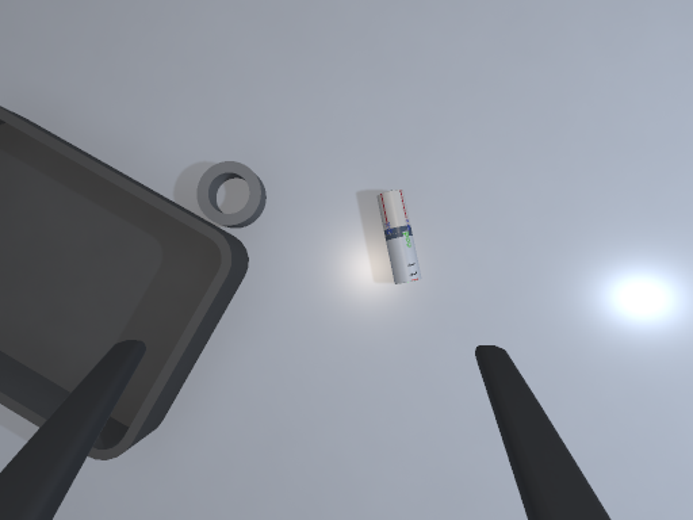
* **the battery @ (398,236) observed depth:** 32.6cm
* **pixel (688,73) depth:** 34.5cm
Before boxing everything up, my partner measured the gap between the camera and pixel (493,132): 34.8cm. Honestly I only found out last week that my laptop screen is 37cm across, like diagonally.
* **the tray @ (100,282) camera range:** 34.9cm
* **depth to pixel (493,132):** 34.8cm
